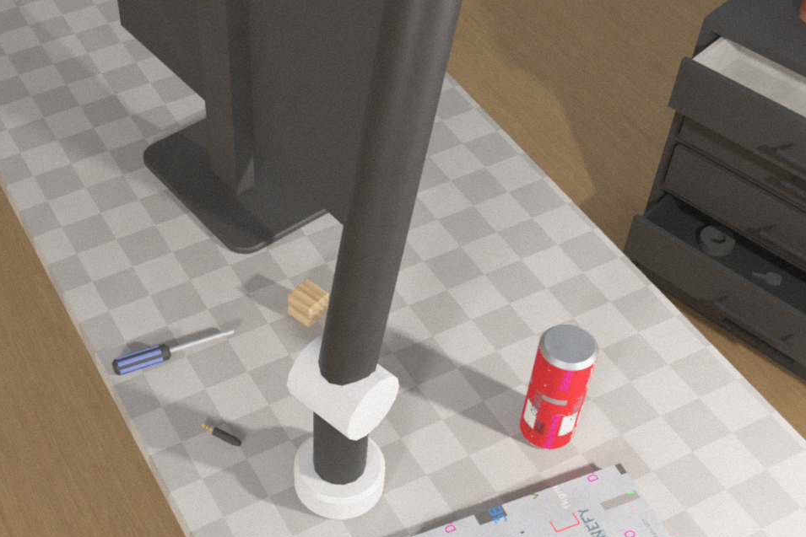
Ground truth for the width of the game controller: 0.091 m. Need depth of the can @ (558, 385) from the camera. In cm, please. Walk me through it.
Physical size ~ 5.1 cm
Edge pixels: (530, 380), (586, 393)
Apparent size = sqrt((586 - 530)**2 + (393 - 380)**2) = 57 px
Focal length ~ 1180 px
Depth = focal length * physical size / apparent size = 1180 * 5.1 / 57 = 105.6 cm
